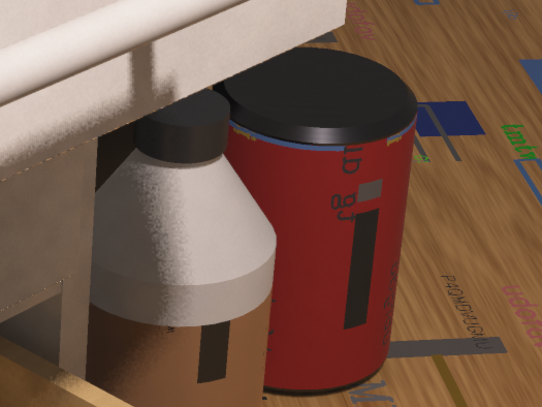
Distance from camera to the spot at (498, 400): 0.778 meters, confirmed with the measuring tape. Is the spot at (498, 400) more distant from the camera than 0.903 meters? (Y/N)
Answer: N
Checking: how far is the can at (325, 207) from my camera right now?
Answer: 0.738 meters
